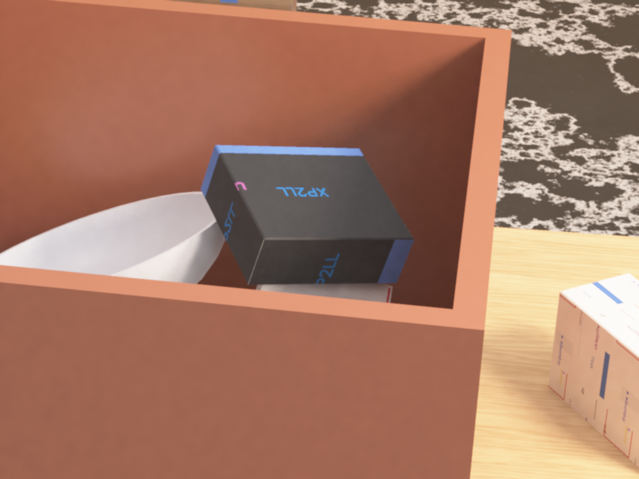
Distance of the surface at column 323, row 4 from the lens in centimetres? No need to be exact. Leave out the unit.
333

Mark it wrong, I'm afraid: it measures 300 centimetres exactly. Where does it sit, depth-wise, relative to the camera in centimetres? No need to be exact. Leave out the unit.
300

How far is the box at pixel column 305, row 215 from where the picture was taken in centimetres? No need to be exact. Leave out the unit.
84

